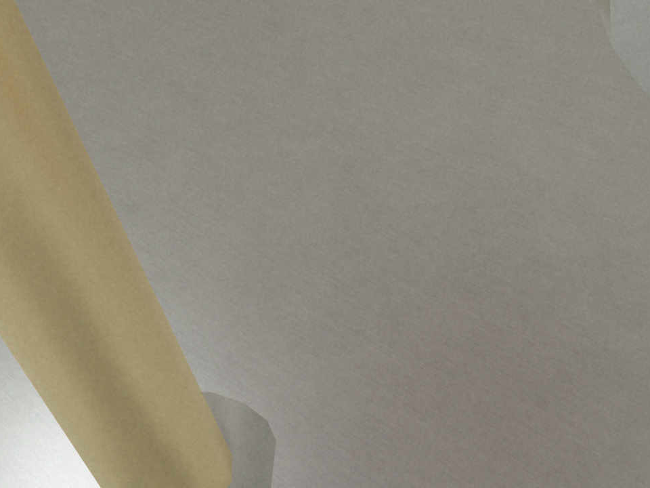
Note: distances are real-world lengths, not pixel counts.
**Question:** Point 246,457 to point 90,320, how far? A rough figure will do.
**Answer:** 20 centimeters

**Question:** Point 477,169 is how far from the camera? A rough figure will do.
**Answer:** 106 centimeters

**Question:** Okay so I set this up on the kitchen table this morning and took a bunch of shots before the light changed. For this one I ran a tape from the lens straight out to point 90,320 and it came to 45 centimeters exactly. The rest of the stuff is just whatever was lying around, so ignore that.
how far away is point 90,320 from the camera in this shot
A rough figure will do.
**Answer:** 45 centimeters

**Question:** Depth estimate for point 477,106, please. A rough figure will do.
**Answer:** 114 centimeters

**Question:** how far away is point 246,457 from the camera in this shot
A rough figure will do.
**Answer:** 61 centimeters

